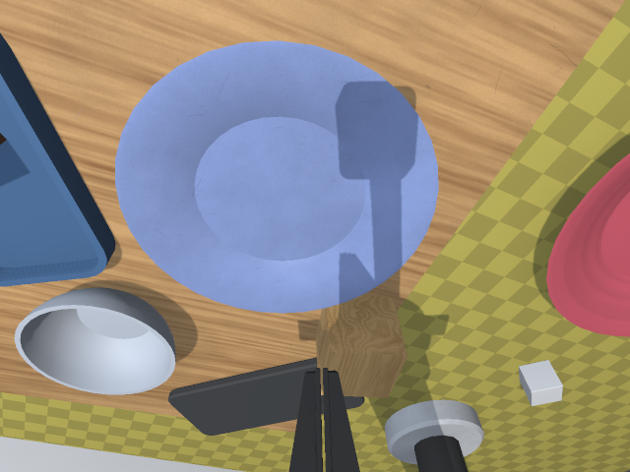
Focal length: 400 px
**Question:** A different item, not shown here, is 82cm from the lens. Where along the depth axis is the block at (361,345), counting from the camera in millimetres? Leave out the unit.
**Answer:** 241

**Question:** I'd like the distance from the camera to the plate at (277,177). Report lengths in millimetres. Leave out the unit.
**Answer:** 209

